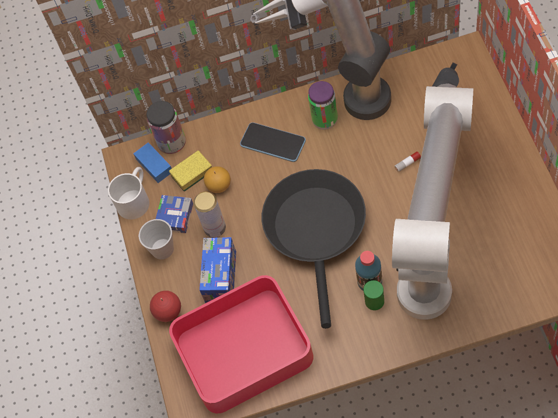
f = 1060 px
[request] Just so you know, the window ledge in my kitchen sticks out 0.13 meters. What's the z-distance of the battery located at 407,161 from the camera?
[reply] 2.49 meters
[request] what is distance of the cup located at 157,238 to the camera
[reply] 2.48 meters
